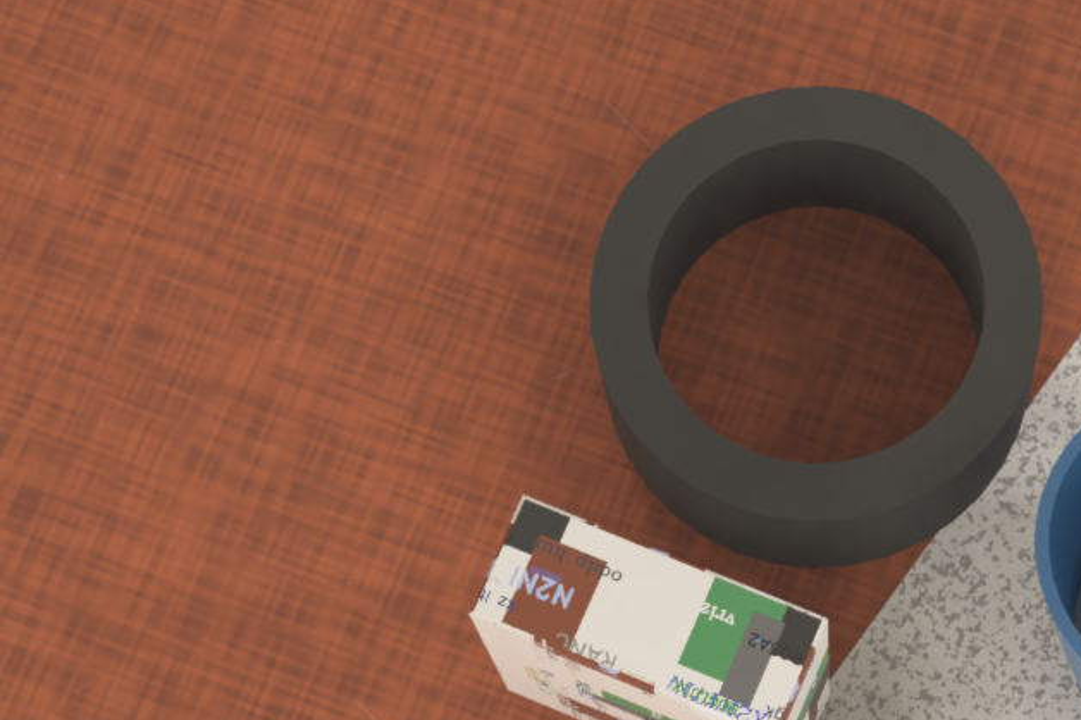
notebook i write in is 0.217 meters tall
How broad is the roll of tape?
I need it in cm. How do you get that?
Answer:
Distance: about 76.5 cm
Edges: (603, 380), (1039, 271)
Size in pixels = sqrt((1039 - 603)^2 + (380 - 271)^2) = 449 px
Focal length: about 3420 px
Physical size = distance * size in pixels / focal length = 76.5 * 449 / 3420 = 10.0 cm
